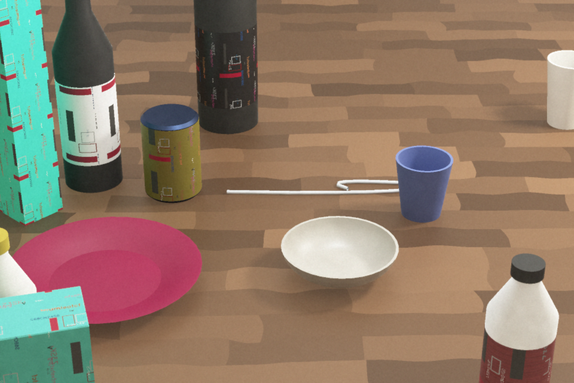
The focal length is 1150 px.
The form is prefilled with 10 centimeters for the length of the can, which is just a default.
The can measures 7 centimeters across.
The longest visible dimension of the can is 13 centimeters.
